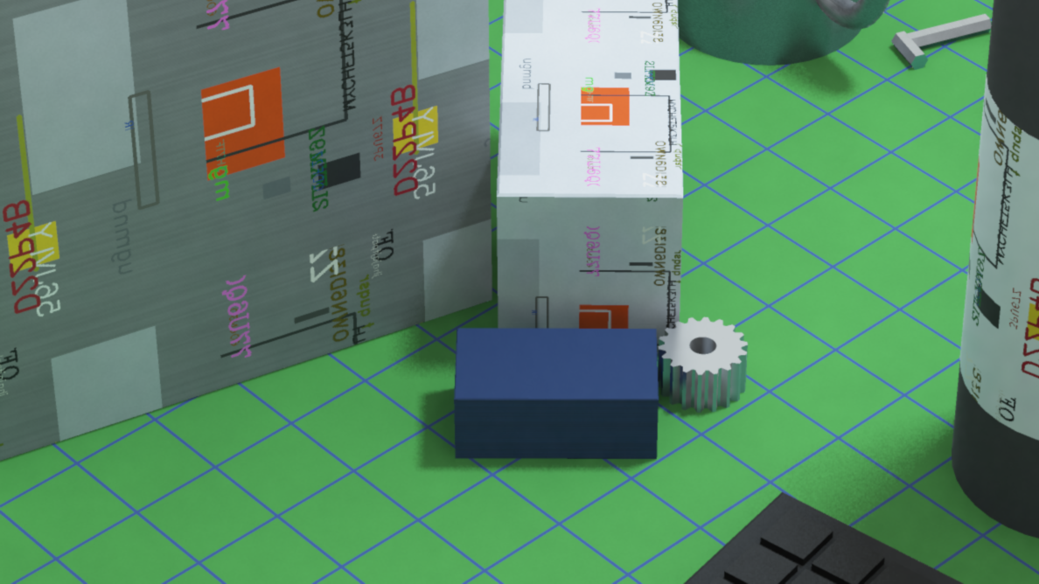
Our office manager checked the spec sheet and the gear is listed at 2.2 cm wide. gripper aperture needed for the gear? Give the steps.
Real size = 2.2 cm (from the question)
So the width is 2.2 cm.
